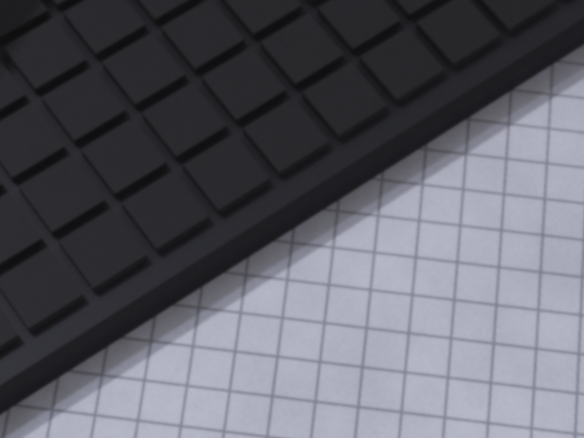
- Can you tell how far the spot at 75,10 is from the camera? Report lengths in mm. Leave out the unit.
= 471
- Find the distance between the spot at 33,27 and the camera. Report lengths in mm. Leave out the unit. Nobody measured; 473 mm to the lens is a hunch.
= 472
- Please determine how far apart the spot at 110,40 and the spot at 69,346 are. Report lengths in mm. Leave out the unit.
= 87
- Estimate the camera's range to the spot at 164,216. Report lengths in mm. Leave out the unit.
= 444
